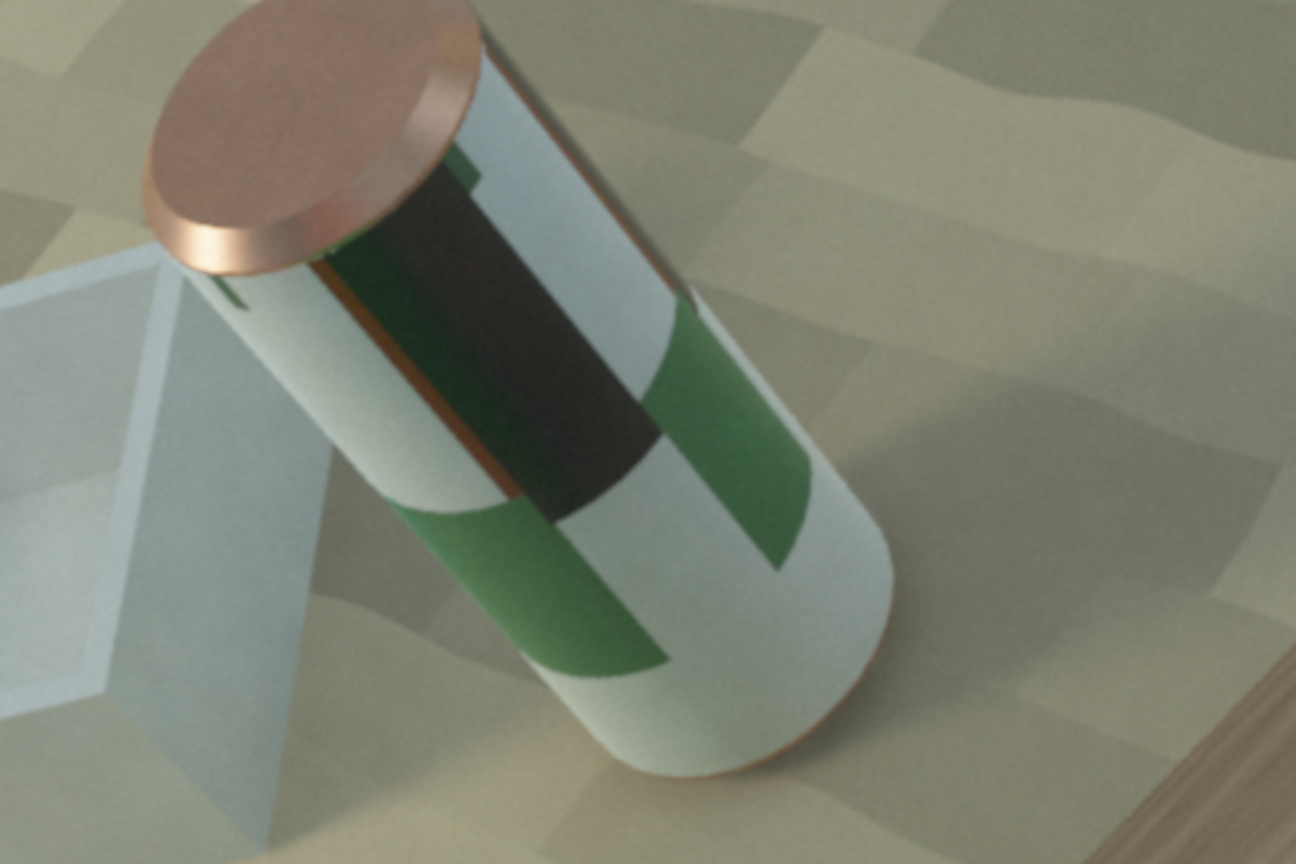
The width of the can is 0.052 meters.
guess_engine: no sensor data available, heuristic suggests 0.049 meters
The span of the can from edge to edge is 0.052 meters.
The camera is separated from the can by 0.716 meters.
